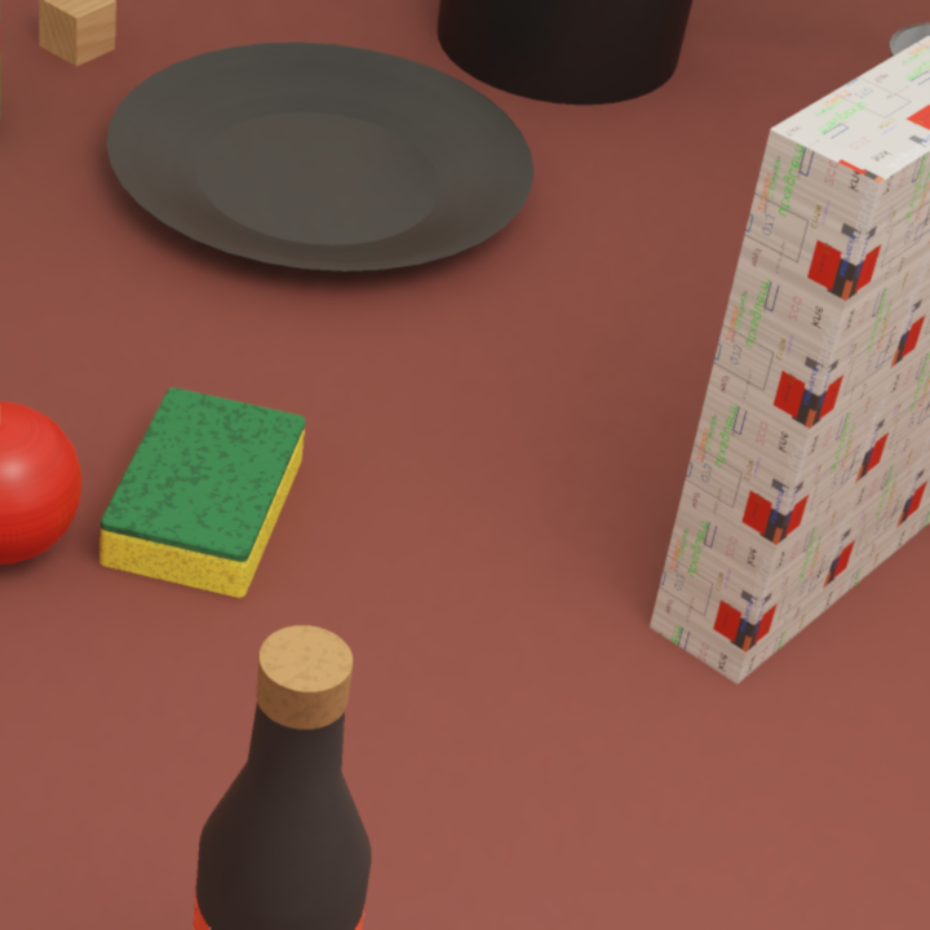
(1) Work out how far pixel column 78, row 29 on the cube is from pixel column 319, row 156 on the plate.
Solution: 18.6 cm.
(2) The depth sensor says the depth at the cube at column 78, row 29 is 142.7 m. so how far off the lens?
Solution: 142.7 m can't be right. It looks like about 142.7 cm.
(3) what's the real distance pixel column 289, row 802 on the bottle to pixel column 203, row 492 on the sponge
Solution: 36.5 cm.
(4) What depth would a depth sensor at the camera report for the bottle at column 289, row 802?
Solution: 73.3 cm.
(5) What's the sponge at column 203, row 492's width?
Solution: 7.9 cm.
